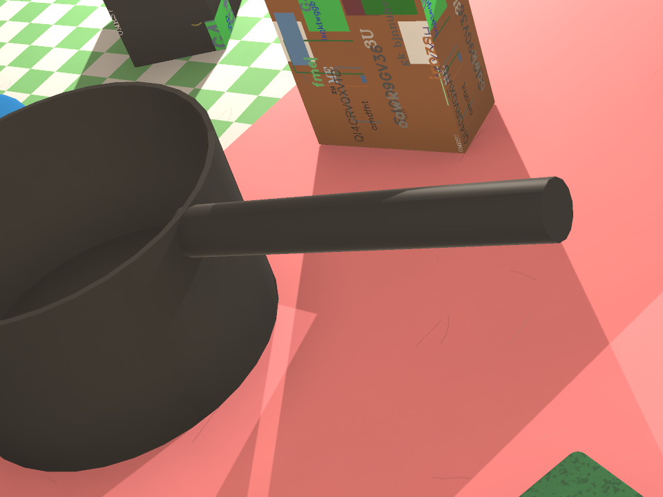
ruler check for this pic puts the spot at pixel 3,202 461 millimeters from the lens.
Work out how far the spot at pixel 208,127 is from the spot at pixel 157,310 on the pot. 68 millimeters.
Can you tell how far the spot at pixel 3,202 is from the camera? 461 millimeters.
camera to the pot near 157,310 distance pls 369 millimeters.
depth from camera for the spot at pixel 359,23 442 millimeters.
